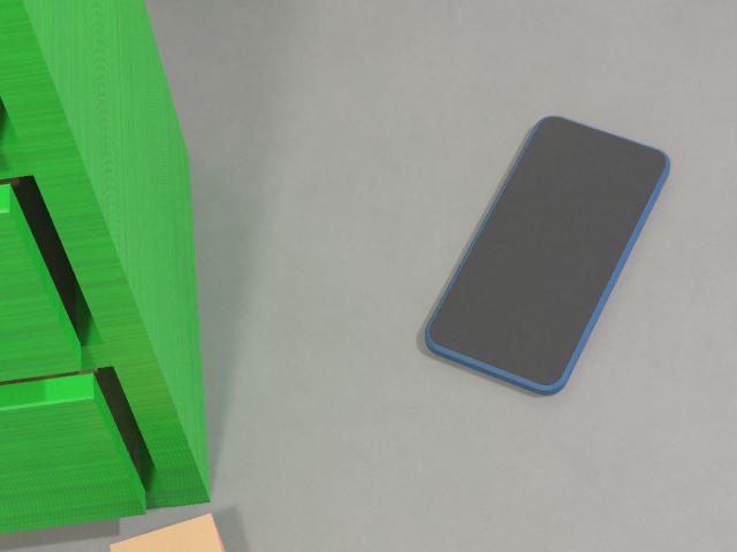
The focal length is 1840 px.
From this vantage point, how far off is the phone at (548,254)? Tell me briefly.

About 89.9 cm.

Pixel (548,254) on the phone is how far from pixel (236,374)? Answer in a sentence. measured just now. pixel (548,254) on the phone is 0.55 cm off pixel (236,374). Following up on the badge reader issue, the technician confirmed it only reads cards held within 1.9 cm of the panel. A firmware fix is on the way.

Roughly 16.3 cm. The 0.55 cm figure must have the wrong number or unit.

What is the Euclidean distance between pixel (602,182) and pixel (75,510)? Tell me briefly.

Approximately 30.6 cm.

